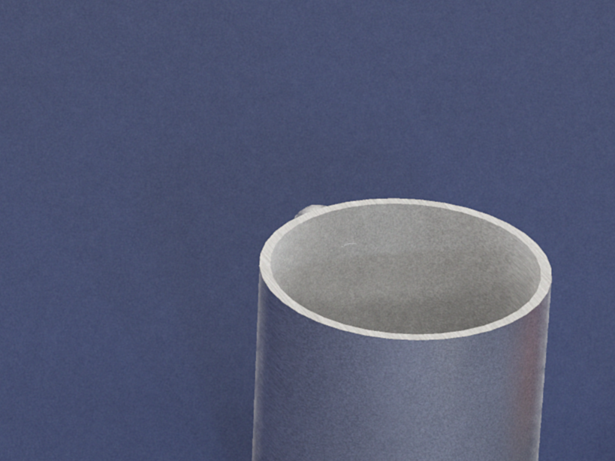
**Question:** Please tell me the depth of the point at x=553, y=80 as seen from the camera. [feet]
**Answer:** 5 feet

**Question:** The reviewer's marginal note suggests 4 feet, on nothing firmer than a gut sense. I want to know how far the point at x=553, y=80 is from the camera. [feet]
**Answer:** 5 feet

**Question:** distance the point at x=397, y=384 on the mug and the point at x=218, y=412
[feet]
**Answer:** 0.4 feet

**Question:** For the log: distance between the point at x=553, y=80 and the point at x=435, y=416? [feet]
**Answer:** 1.1 feet

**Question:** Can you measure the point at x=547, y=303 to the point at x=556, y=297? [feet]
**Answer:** 0.6 feet

